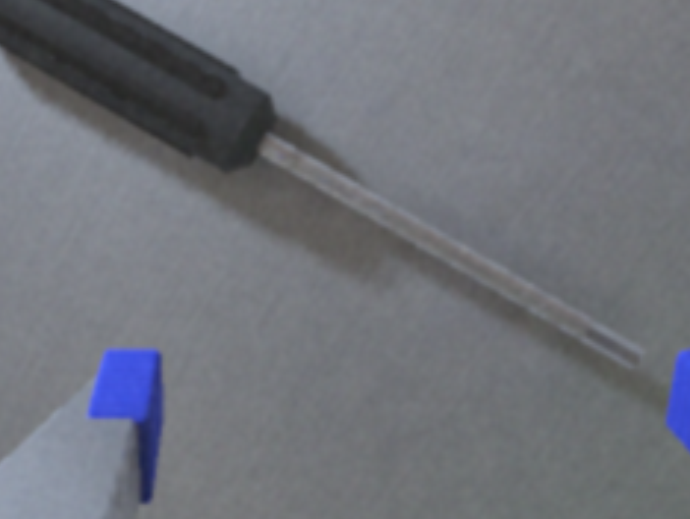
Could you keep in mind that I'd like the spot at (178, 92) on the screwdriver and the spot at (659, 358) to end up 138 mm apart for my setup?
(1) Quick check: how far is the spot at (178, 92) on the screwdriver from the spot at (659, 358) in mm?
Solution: 99
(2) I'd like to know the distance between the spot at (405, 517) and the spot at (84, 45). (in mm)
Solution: 109
